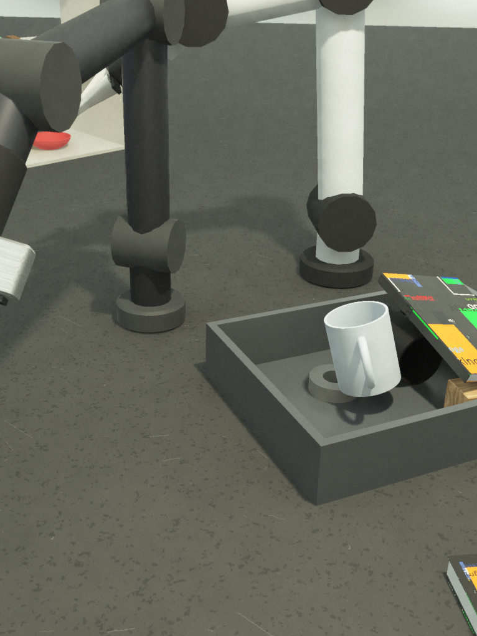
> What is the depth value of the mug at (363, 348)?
Roughly 91.4 centimeters from the viewpoint.
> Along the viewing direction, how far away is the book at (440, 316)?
The depth is 102.1 centimeters.
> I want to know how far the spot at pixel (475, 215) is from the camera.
Depth: 169.7 centimeters.
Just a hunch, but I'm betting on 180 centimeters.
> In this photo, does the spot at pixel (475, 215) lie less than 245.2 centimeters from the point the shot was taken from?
yes
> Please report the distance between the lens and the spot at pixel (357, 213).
128.9 centimeters.
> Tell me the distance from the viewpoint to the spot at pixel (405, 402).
Around 101.4 centimeters.
